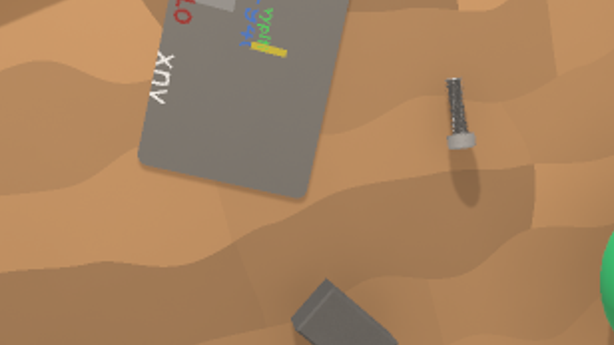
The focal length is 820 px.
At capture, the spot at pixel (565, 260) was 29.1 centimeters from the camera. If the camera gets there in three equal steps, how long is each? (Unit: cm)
9.7 centimeters.
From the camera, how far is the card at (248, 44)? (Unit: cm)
27.5 centimeters.
